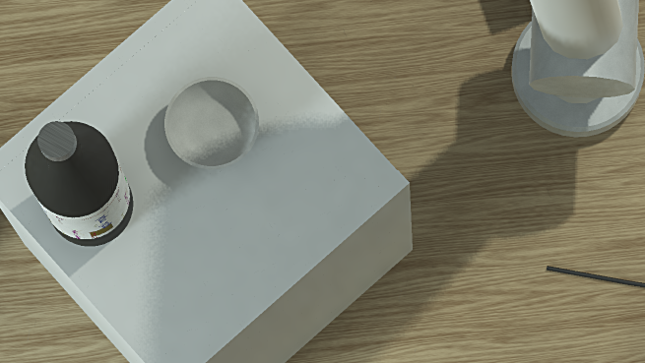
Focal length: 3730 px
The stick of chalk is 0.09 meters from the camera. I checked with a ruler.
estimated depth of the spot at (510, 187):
3.67 meters.
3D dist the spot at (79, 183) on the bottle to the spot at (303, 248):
0.28 meters.
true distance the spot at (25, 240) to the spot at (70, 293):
0.08 meters.
